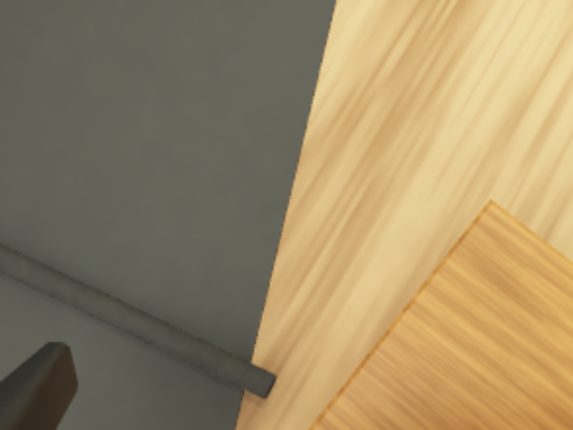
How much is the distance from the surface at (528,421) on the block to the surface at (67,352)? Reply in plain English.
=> Straight-line distance, the surface at (528,421) on the block to the surface at (67,352): 81 millimetres.
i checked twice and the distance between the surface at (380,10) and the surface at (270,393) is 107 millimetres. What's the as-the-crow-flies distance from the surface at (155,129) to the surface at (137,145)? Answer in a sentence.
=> The straight-line distance between the surface at (155,129) and the surface at (137,145) is 6 millimetres.
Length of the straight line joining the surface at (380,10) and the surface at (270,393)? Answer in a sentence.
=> The distance from the surface at (380,10) to the surface at (270,393) is 107 millimetres.
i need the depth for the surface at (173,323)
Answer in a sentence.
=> The distance between the lens and the surface at (173,323) is 210 millimetres.
